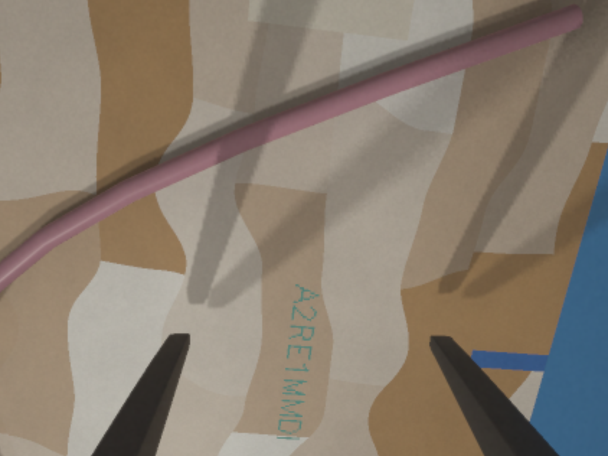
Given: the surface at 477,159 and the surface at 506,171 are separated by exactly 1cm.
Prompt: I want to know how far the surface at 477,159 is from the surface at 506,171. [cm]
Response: 1cm

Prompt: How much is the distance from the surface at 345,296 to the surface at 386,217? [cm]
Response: 3cm

